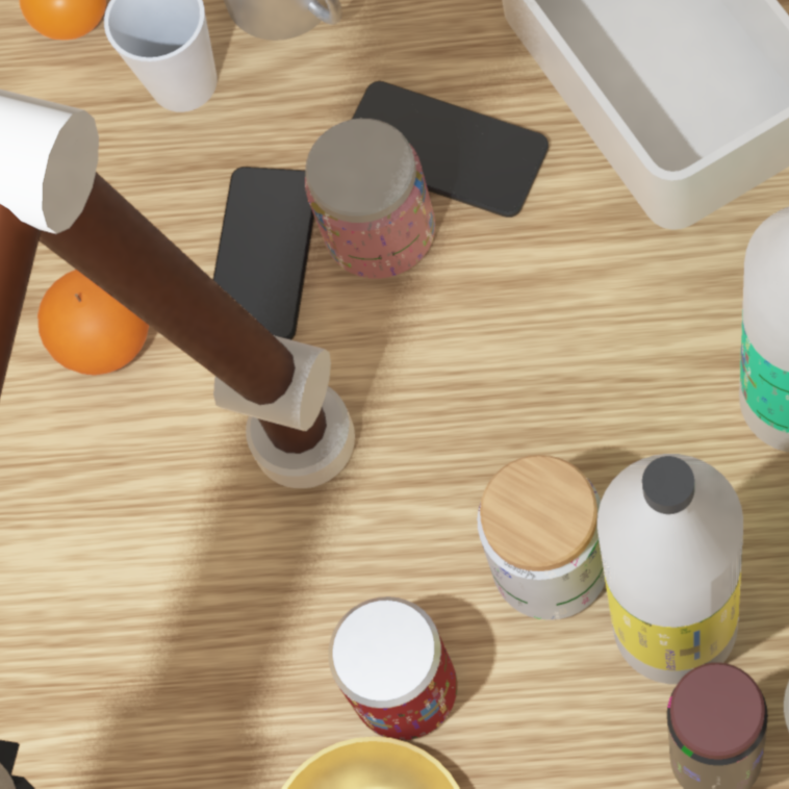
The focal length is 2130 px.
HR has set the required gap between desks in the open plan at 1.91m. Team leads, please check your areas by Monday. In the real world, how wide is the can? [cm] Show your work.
Distance ≈ 138.4 cm
Edge pixels: (346, 698), (441, 639)
Span in the image = √((441 - 346)² + (698 - 639)²) = 112 px
Real span = distance · span in the image / focal length = 138.4 · 112 / 2130 = 7.3 cm
